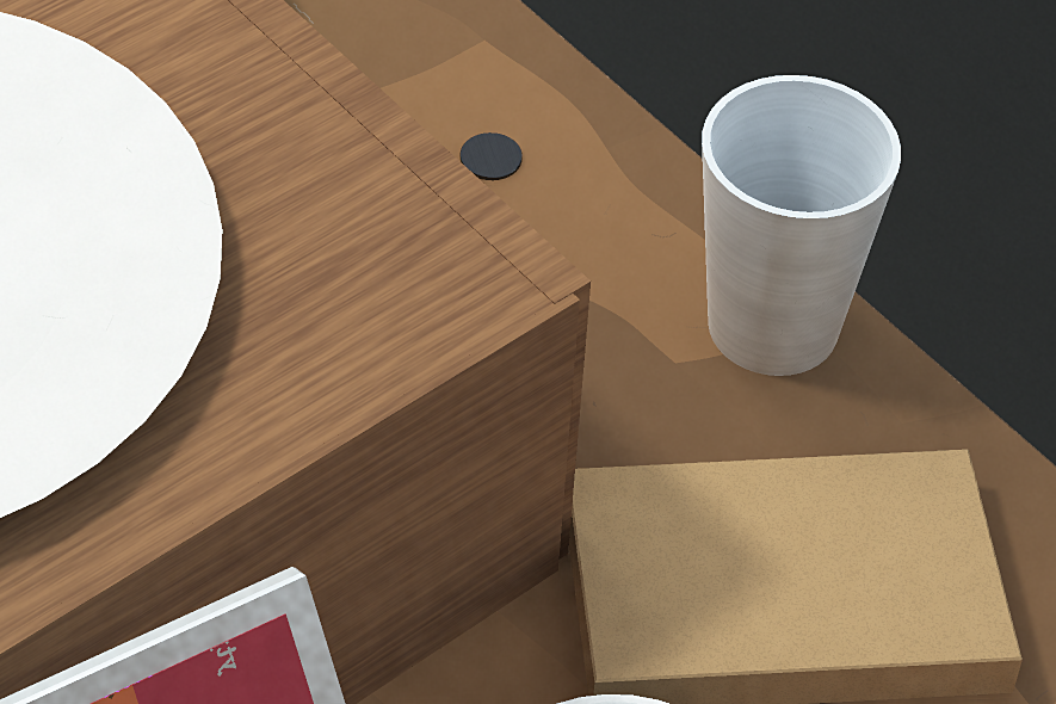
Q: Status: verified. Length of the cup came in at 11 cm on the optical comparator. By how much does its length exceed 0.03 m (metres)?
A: 0.08 m
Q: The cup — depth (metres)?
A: Approx. 1.005 m
